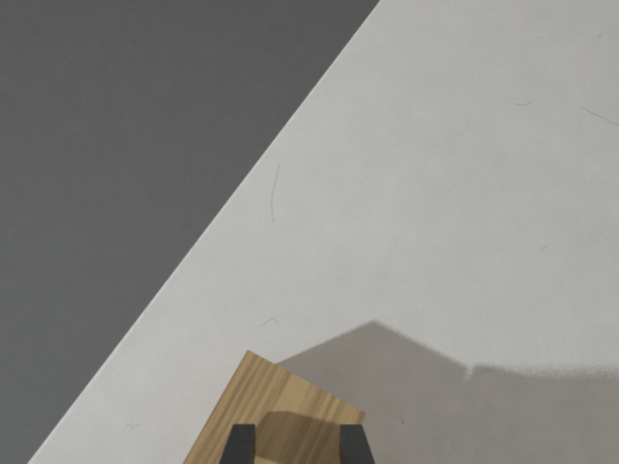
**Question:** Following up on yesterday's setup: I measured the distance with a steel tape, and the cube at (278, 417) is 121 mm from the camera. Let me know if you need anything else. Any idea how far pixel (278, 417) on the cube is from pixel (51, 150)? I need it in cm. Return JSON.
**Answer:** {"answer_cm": 107.6}

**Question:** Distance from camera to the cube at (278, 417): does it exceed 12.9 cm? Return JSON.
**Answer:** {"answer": false}

